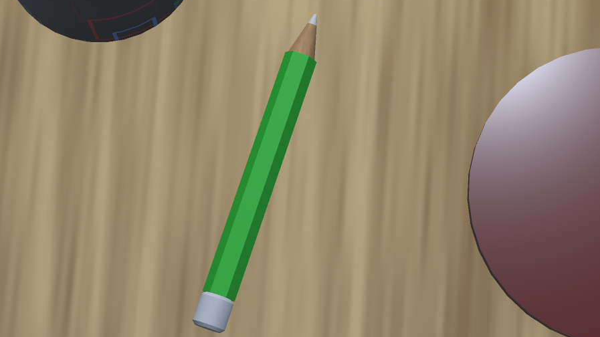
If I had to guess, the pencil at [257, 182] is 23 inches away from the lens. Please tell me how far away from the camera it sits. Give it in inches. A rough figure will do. ~18 inches
